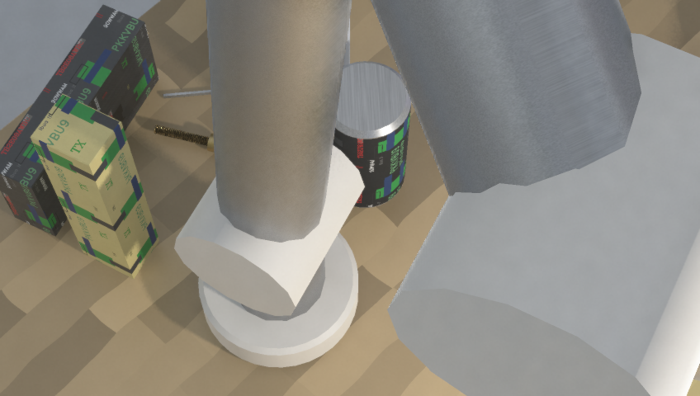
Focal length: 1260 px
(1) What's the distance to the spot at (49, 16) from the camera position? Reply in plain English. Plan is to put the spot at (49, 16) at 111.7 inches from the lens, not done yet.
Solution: The depth at the spot at (49, 16) is 83.1 inches.
